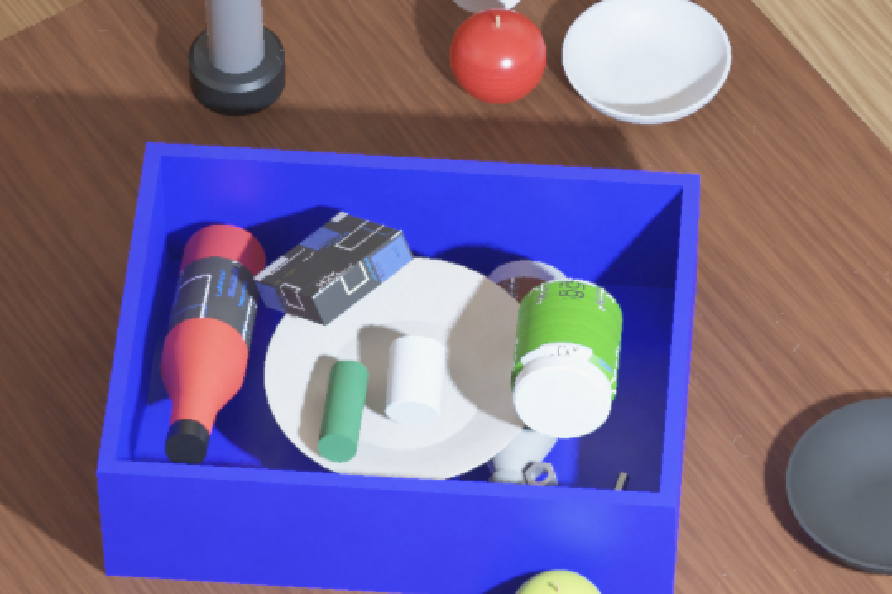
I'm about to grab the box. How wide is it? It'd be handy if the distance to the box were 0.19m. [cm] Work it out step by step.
Depth: about 426.8 cm
Edge pixels: (278, 310), (389, 227)
Size in the image = sqrt((389 - 278)^2 + (310 - 227)^2) = 139 px
Focal length: about 6000 px
True size = depth * size in the image / focal length = 426.8 * 139 / 6000 = 9.9 cm
